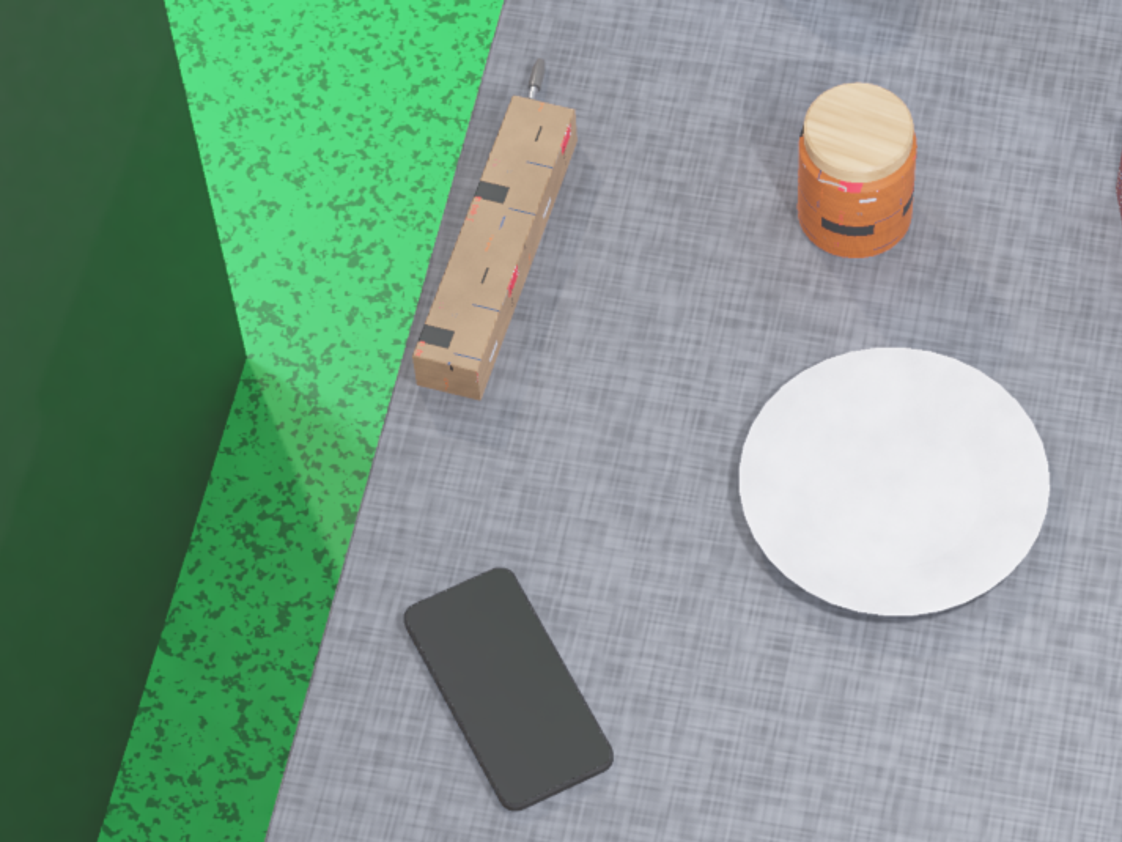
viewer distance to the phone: 2.12 meters
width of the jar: 0.07 meters
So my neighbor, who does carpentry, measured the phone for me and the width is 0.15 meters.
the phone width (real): 0.15 meters
